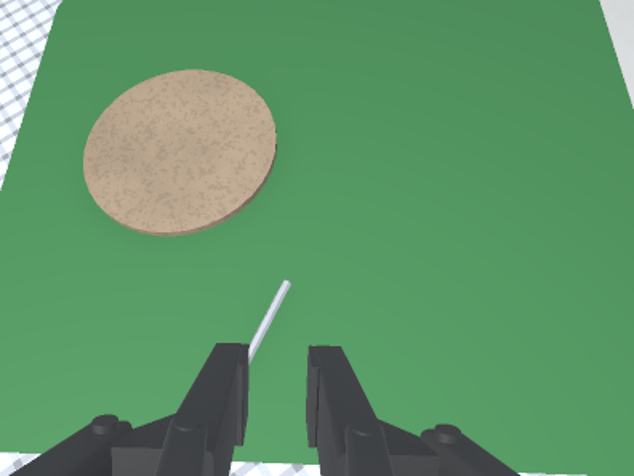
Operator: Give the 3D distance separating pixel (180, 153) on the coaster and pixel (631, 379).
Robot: about 213 millimetres
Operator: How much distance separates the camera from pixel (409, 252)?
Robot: about 214 millimetres
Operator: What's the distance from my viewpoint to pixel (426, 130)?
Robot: about 242 millimetres
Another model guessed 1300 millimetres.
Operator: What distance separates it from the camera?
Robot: about 242 millimetres
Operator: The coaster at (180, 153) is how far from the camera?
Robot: about 236 millimetres
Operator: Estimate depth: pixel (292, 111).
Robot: about 250 millimetres
